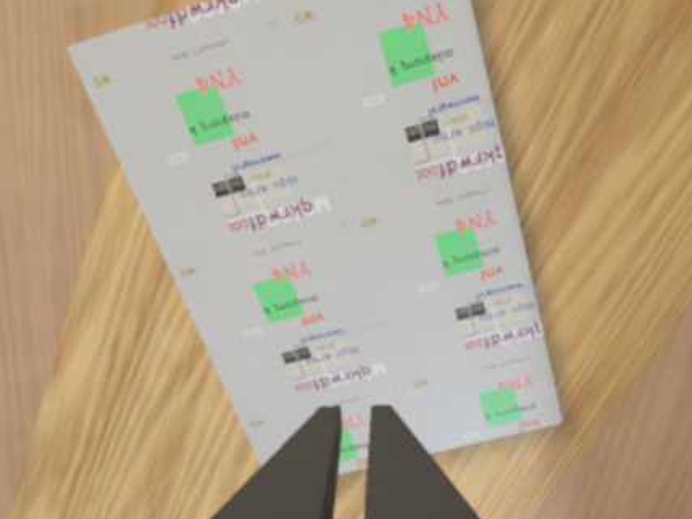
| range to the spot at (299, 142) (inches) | 8.6 |
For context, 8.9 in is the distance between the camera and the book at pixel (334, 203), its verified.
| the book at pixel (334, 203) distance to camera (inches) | 8.9 |
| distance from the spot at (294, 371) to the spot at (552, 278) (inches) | 4.9 |
